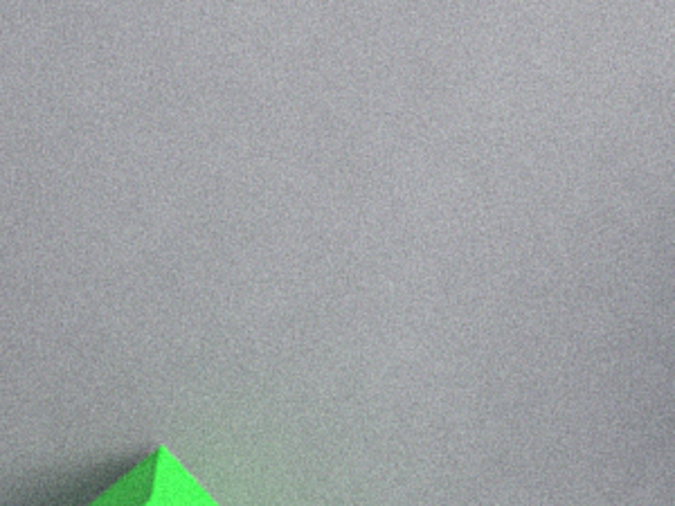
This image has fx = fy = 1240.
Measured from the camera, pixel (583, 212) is 187mm away.
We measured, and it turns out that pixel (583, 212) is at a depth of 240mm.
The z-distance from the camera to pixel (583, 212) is 240mm.
